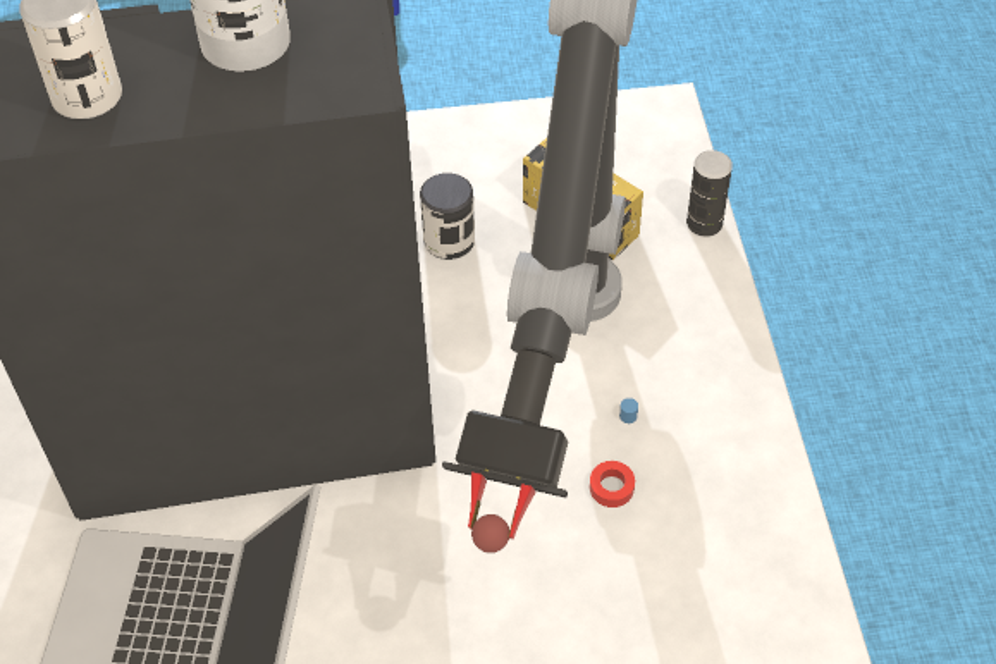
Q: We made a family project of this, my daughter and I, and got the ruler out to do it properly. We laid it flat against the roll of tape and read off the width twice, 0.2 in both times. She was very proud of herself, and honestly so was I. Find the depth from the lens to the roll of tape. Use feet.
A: 6.1ft
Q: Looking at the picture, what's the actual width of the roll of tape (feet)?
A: About 0.2ft, going by the photo. Is 0.2 in a typo?
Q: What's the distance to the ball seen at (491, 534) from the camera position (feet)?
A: 5ft
